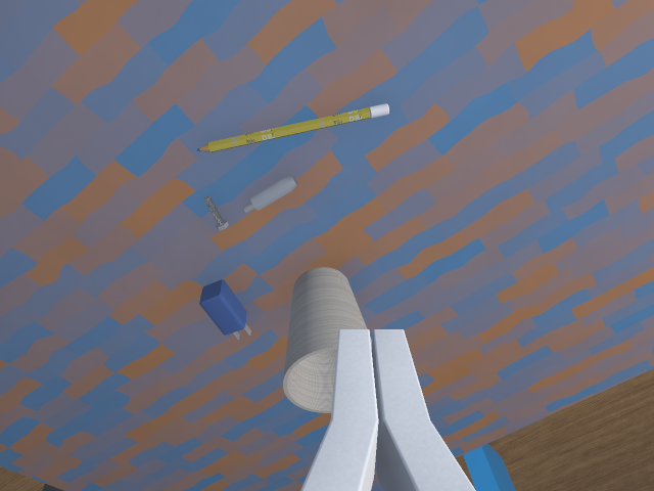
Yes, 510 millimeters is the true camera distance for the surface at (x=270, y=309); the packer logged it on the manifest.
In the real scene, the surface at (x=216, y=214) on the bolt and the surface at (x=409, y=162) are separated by 193 millimeters, point to point.
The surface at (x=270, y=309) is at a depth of 510 millimeters.
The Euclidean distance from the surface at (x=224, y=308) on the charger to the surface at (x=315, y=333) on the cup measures 123 millimeters.
